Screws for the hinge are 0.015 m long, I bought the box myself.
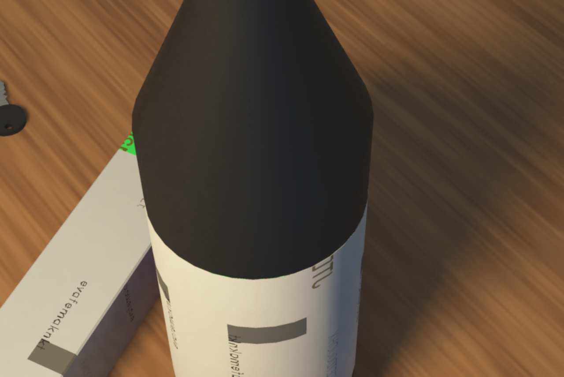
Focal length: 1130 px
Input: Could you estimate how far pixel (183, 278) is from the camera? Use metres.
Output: About 0.37 m.
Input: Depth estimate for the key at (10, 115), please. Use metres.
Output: It's 0.6 m away.
